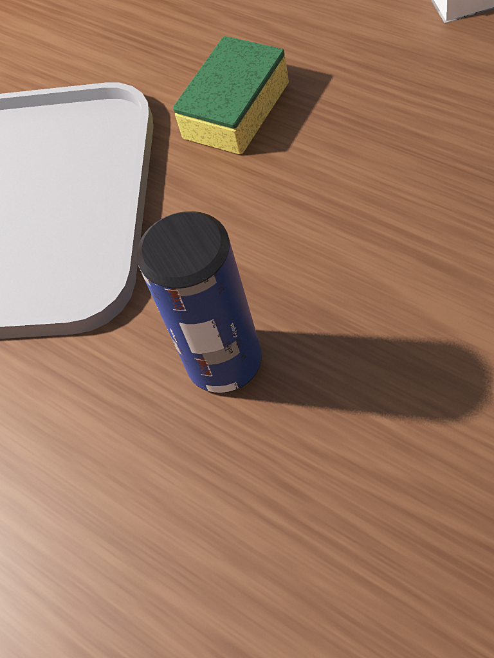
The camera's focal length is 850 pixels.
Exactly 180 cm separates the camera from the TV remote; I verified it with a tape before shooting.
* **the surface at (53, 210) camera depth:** 68.1 cm
